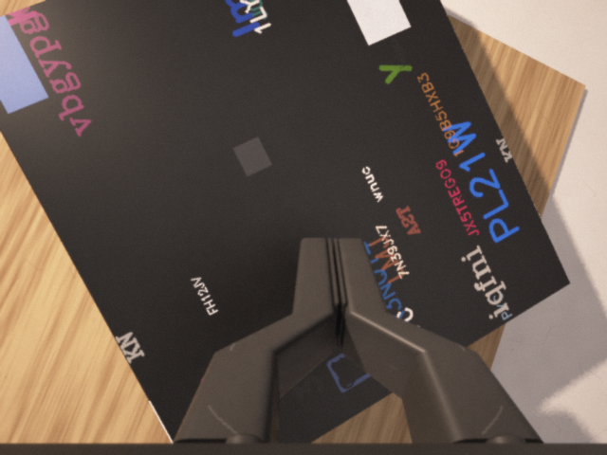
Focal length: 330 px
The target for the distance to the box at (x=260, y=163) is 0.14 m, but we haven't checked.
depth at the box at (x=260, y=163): 0.142 m
